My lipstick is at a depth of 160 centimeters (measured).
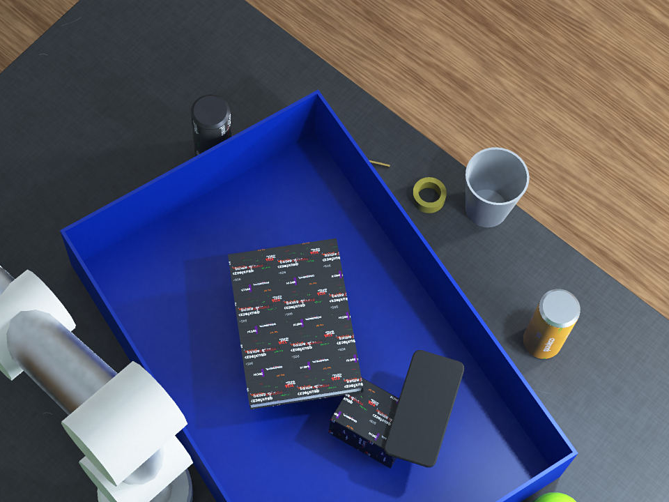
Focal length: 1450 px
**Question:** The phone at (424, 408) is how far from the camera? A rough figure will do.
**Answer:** 185 centimeters

